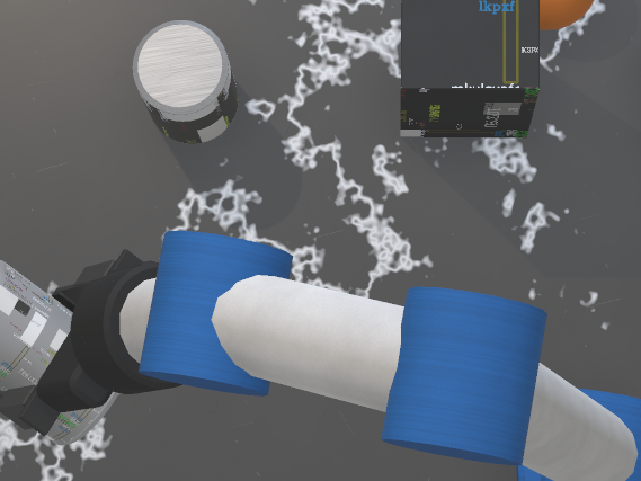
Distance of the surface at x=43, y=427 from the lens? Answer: ~160 cm
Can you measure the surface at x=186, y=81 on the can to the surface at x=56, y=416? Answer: ~31 cm
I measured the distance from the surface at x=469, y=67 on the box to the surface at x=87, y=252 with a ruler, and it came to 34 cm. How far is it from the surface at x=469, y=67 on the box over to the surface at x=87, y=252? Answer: 34 cm
